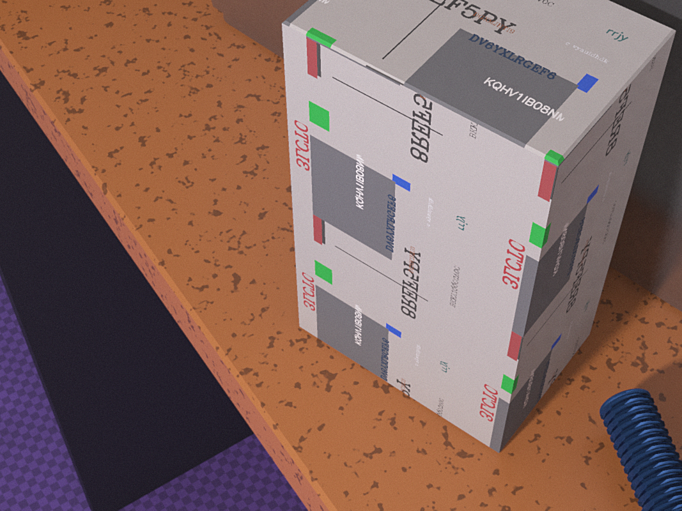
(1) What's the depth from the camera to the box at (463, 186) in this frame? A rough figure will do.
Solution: 0.34 m
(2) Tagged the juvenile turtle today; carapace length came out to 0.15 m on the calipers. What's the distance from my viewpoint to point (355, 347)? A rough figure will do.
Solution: 0.45 m
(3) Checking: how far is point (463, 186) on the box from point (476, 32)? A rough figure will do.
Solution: 0.04 m
